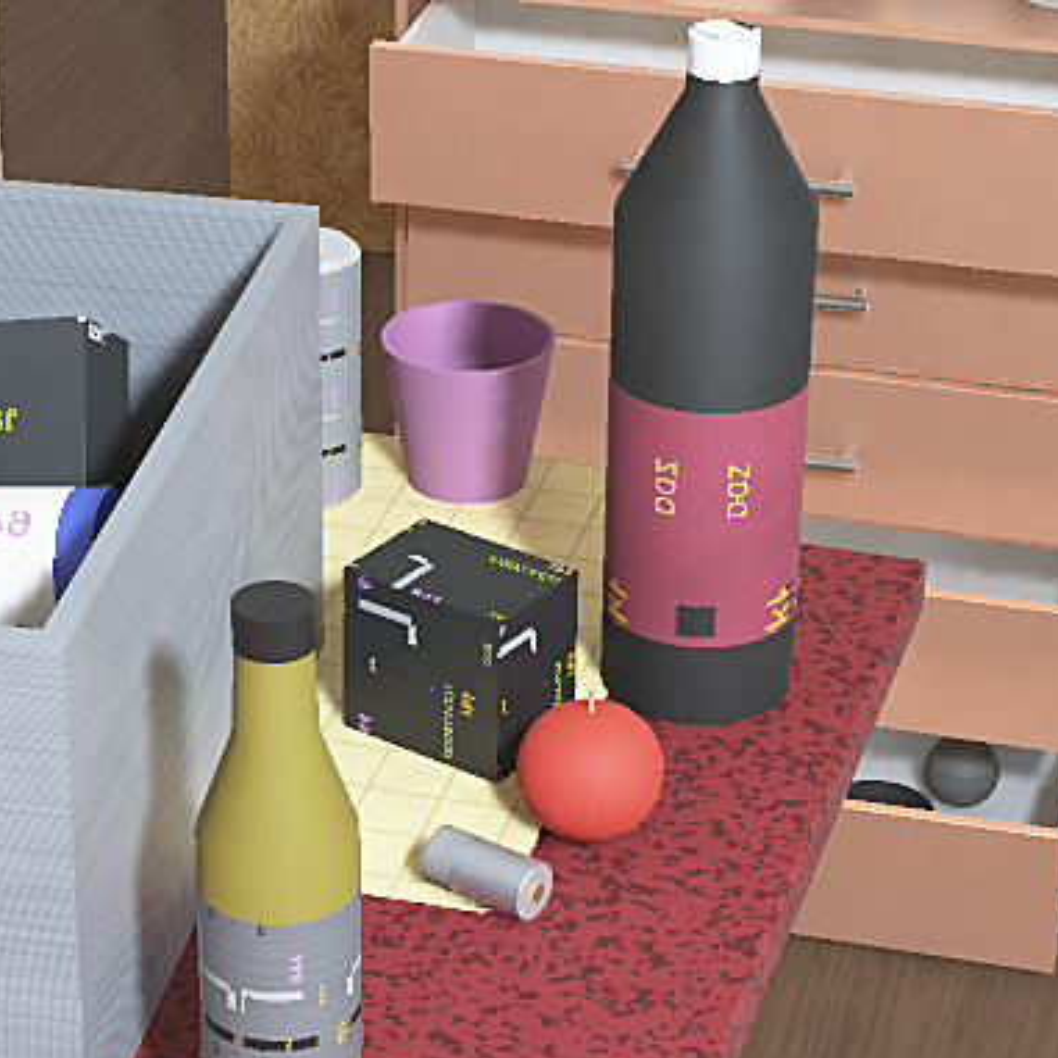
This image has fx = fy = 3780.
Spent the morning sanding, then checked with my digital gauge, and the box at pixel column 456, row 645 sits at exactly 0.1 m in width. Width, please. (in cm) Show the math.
Actual span = 10.0 cm (given)
So the width is 10.0 cm.
